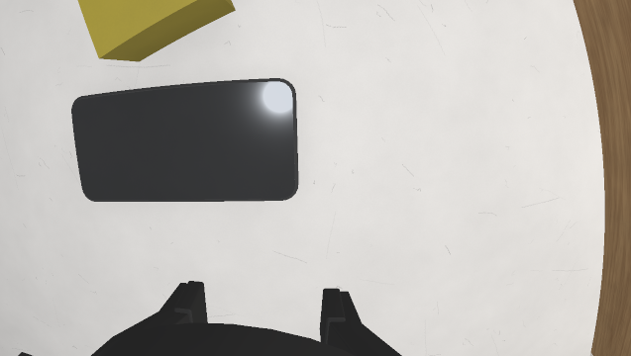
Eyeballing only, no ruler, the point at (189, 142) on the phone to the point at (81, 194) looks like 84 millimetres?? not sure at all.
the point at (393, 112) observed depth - 210 millimetres
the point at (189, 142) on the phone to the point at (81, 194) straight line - 100 millimetres
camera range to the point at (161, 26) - 156 millimetres
